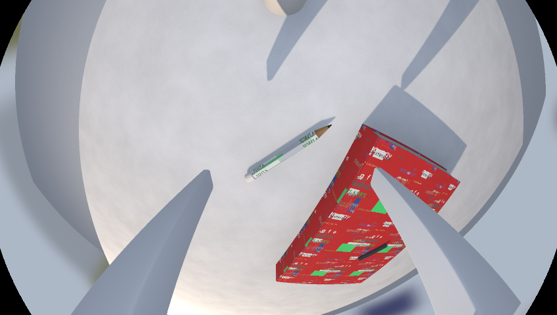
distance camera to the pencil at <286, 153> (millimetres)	148
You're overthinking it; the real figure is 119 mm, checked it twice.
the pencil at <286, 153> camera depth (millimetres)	119
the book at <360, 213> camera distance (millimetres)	124
